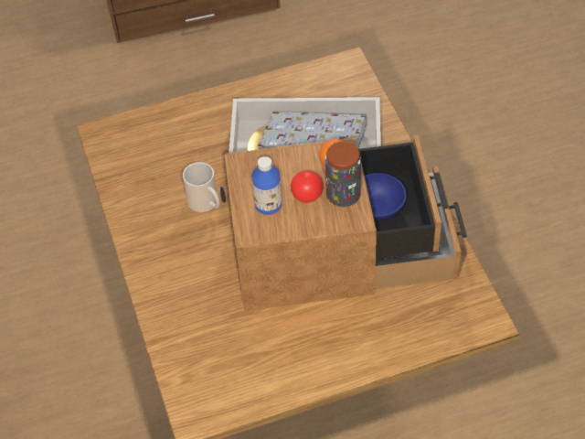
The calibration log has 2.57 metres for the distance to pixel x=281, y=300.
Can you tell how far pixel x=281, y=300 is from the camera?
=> 2.57 metres
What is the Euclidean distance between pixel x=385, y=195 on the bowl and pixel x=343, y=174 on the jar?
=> 0.26 metres
